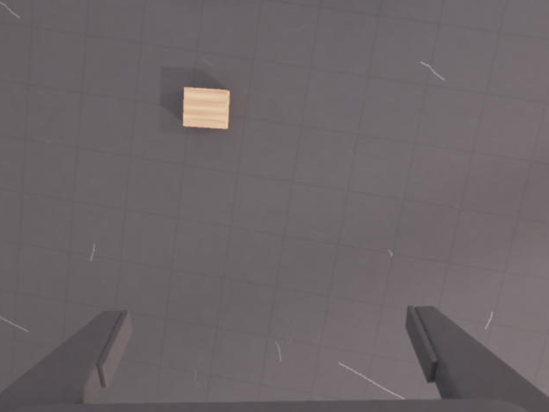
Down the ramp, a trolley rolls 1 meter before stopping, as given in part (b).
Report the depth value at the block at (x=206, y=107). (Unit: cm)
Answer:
37.2 cm
